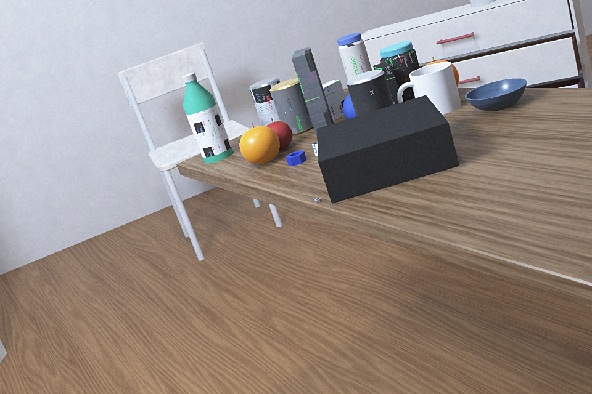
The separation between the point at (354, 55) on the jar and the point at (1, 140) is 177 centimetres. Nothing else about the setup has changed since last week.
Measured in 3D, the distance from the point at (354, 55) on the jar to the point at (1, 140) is 177 centimetres.
